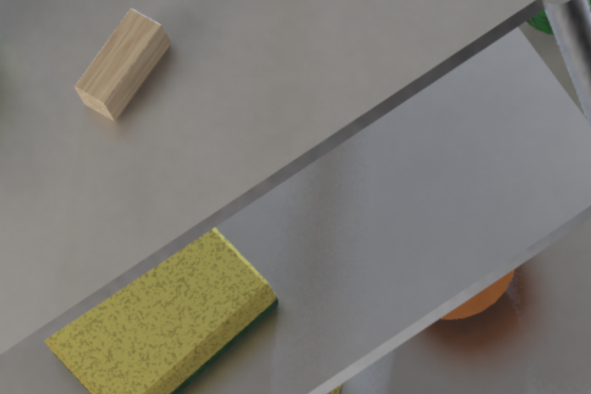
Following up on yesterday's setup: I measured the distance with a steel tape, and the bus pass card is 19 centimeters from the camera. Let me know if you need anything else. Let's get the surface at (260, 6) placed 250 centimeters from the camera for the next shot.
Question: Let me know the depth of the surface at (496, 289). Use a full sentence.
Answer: The camera is separated from the surface at (496, 289) by 256 centimeters.

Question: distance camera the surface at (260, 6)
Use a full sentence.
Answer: The scene depth at the surface at (260, 6) is 217 centimeters.

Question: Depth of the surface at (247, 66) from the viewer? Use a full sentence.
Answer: The camera sees the surface at (247, 66) at a depth of 216 centimeters.

